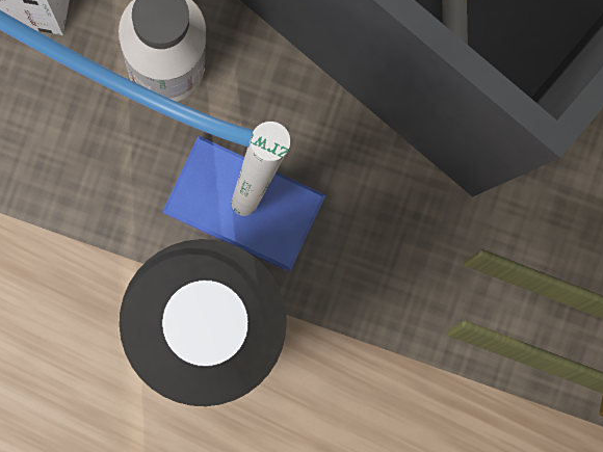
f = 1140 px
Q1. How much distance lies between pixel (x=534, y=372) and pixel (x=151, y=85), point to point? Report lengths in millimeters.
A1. 292 mm

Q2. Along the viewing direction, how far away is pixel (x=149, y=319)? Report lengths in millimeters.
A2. 479 mm

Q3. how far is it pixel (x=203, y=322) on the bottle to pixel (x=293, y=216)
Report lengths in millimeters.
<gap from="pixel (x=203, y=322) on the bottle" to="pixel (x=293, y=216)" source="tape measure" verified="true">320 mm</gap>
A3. 320 mm

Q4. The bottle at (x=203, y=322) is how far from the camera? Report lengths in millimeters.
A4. 430 mm

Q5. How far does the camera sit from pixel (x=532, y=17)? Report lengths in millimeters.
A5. 784 mm

